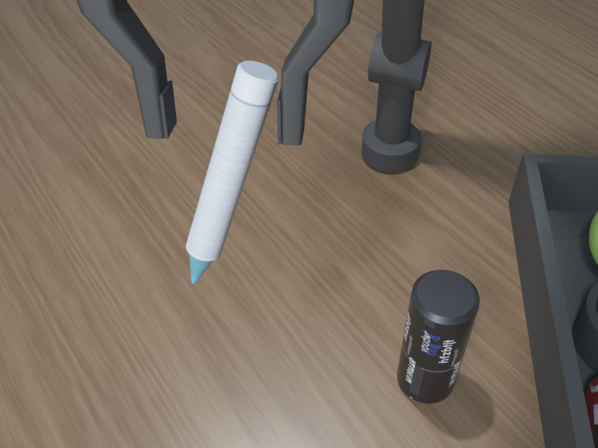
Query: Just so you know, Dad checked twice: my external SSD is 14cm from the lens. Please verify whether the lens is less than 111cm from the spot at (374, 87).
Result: yes
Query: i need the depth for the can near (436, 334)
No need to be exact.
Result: 51cm
